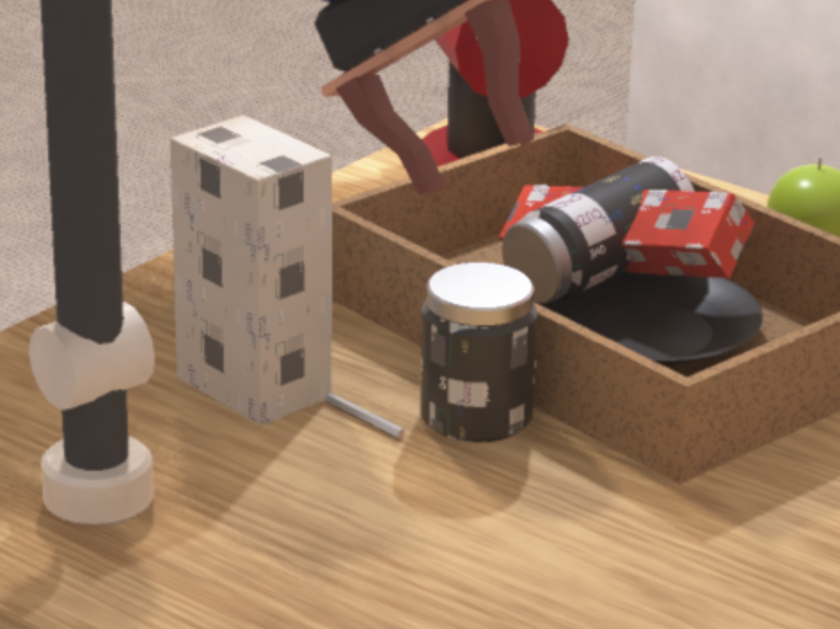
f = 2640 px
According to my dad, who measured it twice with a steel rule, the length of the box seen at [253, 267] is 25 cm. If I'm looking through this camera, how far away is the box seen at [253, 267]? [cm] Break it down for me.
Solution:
Physical size = 25.0 cm, as given
Edge pixels: (251, 119), (251, 420)
Size in pixels = 420 − 119 = 301 px
Distance = focal length × physical size ÷ size in pixels = 2640 × 25.0 ÷ 301 = 219.3 cm
